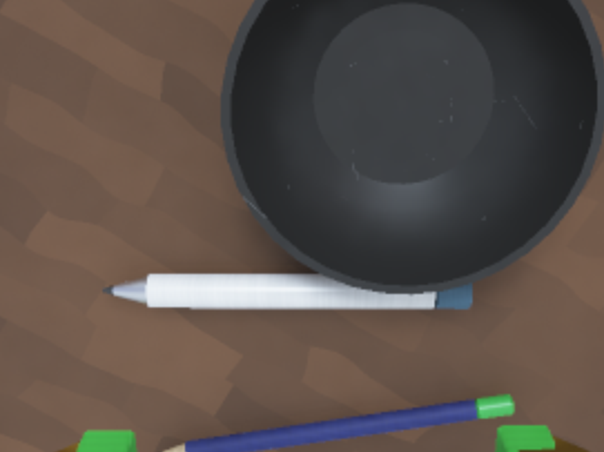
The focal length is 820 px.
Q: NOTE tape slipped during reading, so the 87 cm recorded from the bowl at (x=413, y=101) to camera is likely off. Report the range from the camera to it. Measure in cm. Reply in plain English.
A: 27.8 cm or so.
